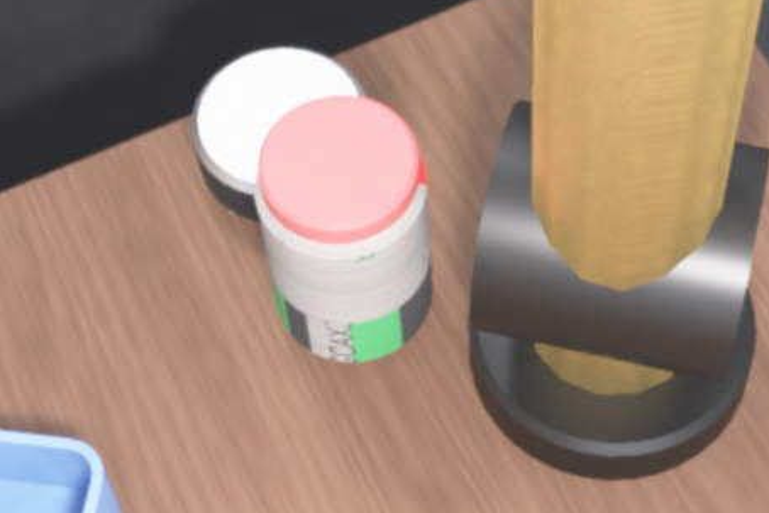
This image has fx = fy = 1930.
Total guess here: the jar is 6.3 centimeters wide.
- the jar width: 7 centimeters
